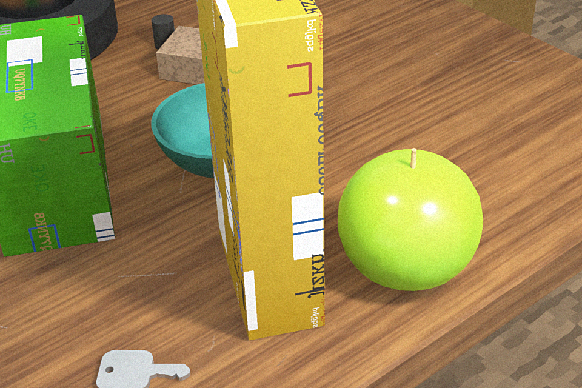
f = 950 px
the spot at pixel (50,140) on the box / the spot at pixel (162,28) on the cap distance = 219 millimeters.
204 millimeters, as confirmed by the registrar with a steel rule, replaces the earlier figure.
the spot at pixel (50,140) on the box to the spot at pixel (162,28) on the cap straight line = 204 millimeters.
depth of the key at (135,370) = 416 millimeters.
